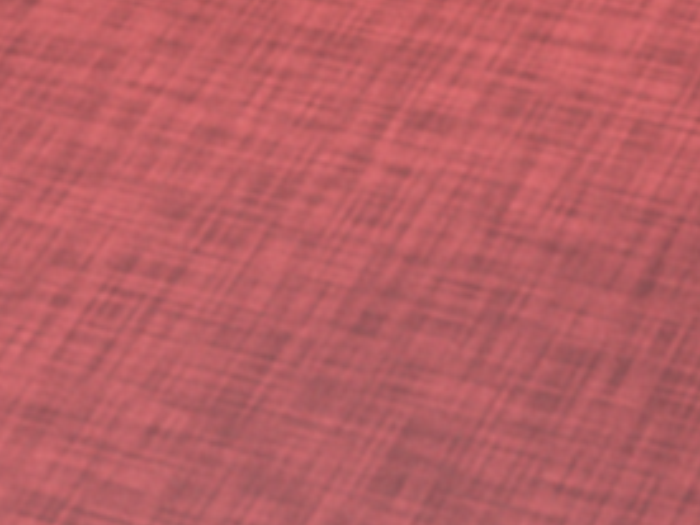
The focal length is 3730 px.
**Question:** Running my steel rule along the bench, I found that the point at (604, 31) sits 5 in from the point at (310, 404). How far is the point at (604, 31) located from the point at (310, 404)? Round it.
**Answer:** 5 in.

